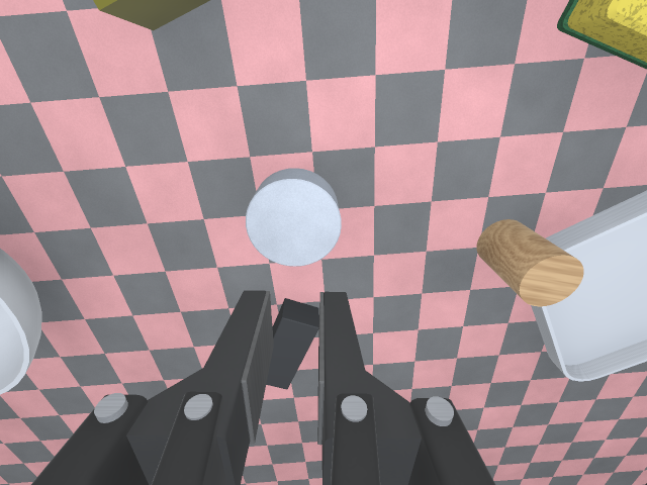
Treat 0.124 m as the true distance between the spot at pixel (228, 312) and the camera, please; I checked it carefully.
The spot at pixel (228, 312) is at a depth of 0.124 m.
